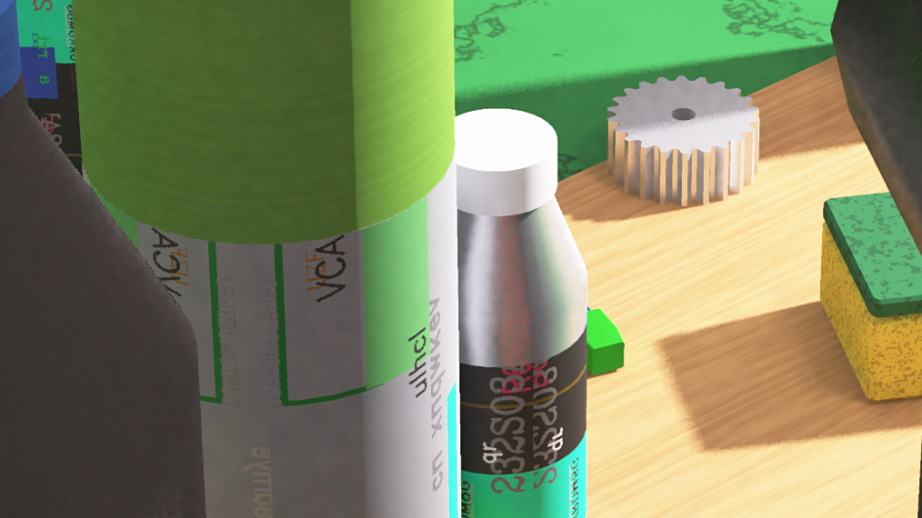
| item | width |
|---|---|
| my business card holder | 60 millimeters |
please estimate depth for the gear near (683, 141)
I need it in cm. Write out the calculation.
Actual size ~ 4.5 cm
Endpoints: (607, 141), (758, 141)
Size in pixels = 758 - 607 = 151 px
Focal length ~ 4510 px
Distance = focal length * actual size / size in pixels = 4510 * 4.5 / 151 = 134.4 cm
